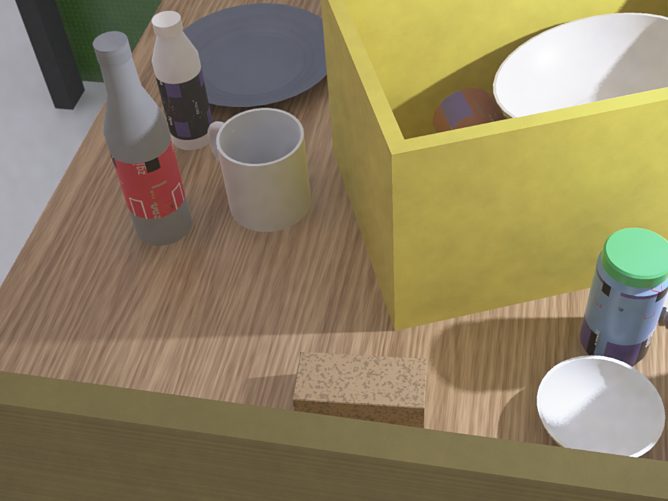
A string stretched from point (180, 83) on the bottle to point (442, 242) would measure 366 mm.
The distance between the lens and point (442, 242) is 760 mm.
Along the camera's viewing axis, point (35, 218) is 2174 mm out.
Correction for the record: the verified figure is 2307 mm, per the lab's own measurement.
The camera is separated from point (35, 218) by 2307 mm.
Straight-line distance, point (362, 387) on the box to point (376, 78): 274 mm.
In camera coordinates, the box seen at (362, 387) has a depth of 803 mm.
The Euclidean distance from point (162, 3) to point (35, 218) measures 1155 mm.
